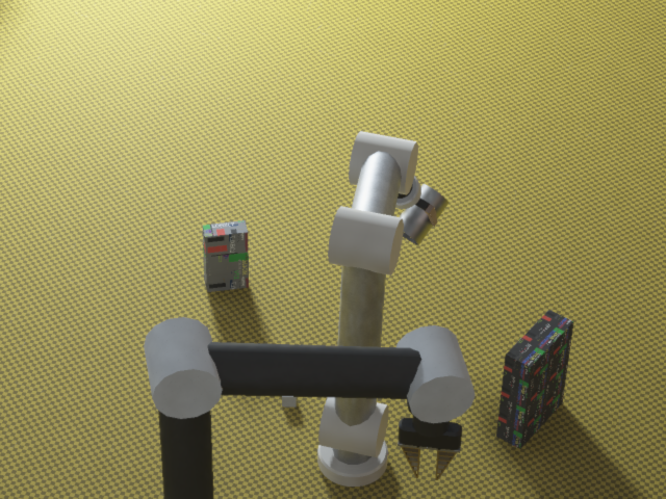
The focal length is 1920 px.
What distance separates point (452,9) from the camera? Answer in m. 4.91 m.
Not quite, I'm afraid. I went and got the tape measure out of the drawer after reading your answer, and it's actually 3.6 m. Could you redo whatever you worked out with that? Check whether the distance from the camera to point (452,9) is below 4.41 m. Yes.
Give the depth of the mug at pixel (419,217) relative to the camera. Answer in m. 2.88 m.
